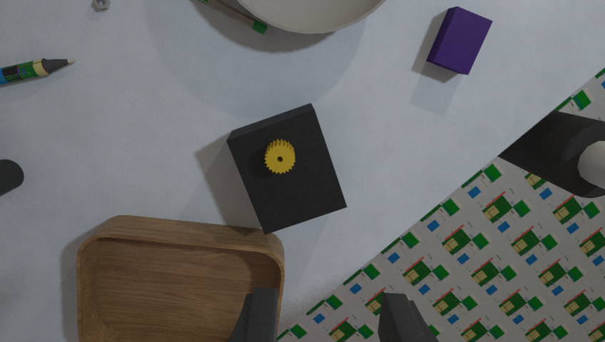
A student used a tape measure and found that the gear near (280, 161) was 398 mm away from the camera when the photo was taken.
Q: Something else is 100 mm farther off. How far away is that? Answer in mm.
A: 498 mm
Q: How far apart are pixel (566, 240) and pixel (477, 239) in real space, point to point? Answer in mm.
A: 287 mm
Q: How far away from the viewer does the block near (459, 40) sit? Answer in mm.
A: 426 mm
